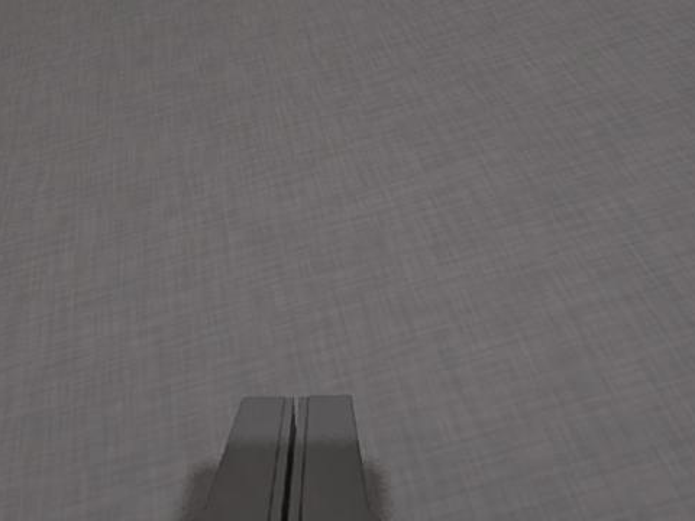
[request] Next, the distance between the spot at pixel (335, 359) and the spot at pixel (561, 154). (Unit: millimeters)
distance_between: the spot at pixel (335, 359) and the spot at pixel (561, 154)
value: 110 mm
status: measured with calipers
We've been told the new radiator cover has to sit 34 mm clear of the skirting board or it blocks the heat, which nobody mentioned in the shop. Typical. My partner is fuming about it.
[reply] 110 mm
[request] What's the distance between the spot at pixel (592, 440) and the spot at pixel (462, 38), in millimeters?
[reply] 181 mm
